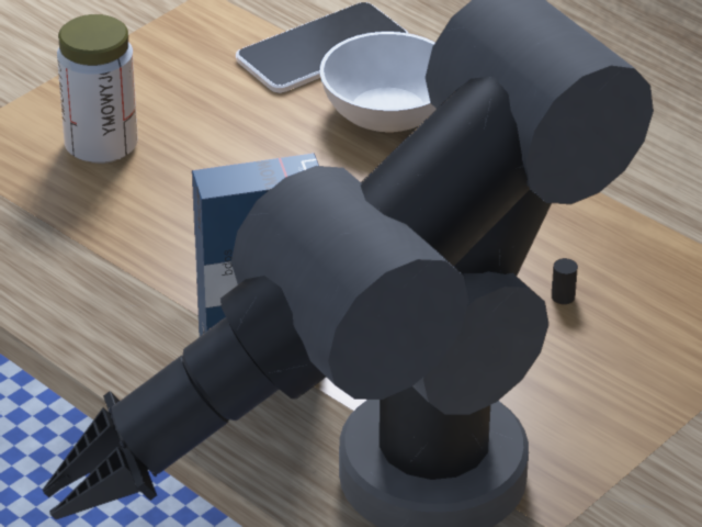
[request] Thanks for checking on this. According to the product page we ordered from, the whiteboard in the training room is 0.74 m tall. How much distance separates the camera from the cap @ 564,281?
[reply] 1.9 m.
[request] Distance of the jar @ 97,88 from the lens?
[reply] 1.99 m.
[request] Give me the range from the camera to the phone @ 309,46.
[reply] 2.17 m.
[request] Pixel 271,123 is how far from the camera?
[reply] 2.09 m.
